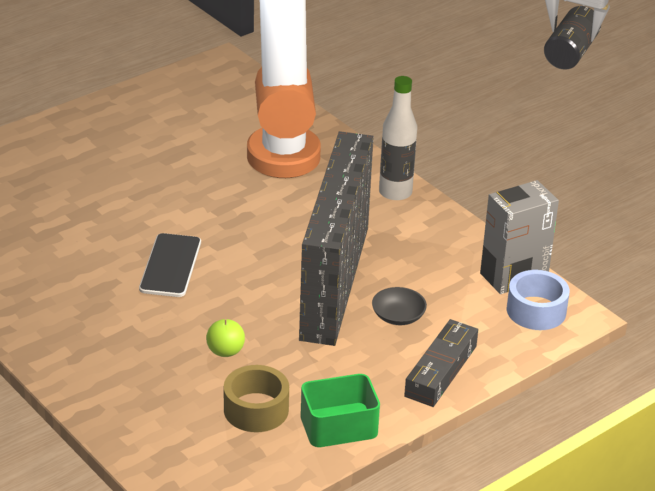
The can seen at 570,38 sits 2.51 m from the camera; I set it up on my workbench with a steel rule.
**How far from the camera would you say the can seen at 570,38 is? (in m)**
2.51 m

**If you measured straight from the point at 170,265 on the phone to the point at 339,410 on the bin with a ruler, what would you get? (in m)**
~0.36 m

